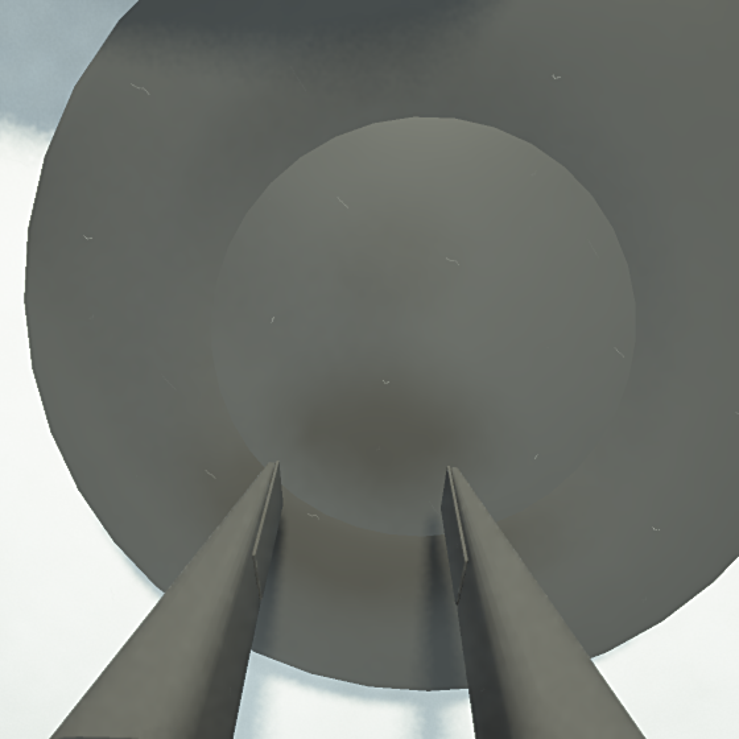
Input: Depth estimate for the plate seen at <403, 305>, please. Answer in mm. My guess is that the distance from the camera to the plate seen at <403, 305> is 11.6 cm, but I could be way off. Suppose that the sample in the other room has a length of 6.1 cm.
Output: 128
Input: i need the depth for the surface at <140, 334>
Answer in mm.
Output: 127
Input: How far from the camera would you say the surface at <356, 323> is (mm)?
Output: 130
